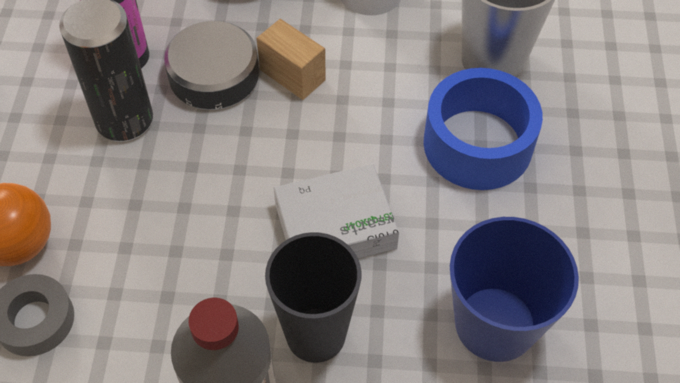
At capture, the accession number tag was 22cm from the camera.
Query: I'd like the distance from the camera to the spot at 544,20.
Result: 79.5cm
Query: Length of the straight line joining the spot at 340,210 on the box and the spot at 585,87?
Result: 27.8cm
